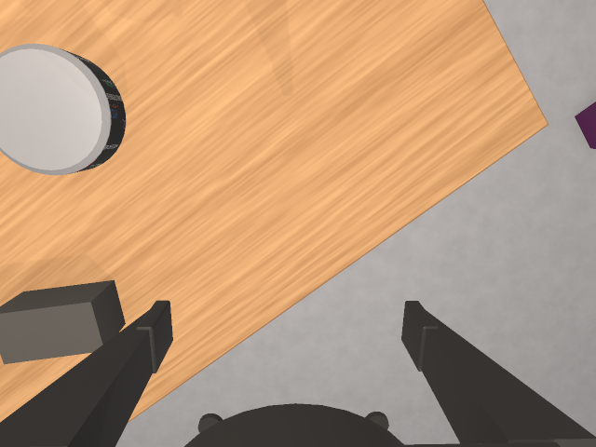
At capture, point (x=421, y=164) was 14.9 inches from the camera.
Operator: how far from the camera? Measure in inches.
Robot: 14.9 inches
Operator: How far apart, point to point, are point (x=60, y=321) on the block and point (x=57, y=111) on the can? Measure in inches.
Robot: 7.5 inches
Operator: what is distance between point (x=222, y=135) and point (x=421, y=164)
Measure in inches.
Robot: 8 inches
